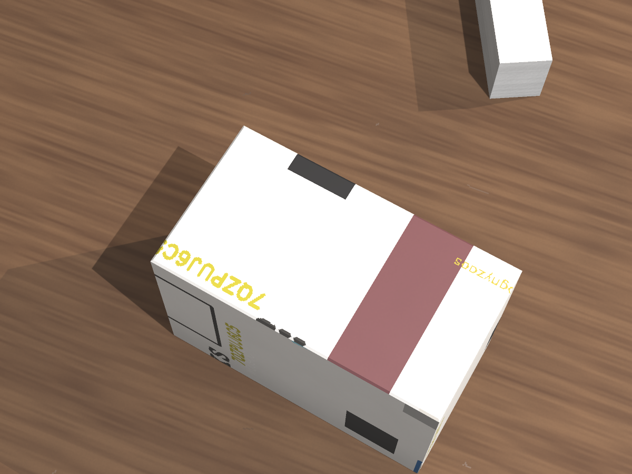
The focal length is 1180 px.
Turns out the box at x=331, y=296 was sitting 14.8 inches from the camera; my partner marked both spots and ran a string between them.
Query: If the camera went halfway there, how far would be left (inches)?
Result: 7.4 inches.
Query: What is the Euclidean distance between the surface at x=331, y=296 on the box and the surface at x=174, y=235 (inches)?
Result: ~2.2 inches.
